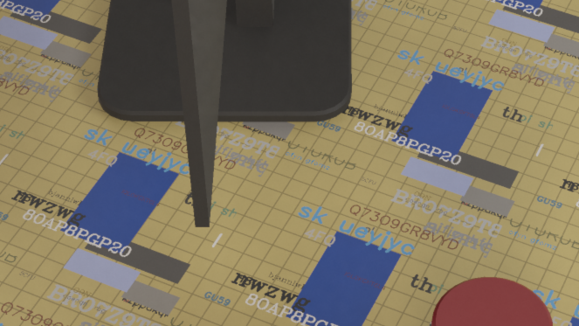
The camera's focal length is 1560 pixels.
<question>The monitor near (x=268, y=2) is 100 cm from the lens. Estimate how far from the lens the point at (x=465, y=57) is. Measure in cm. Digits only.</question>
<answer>100.8</answer>
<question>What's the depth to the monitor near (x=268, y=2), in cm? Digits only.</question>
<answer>100</answer>
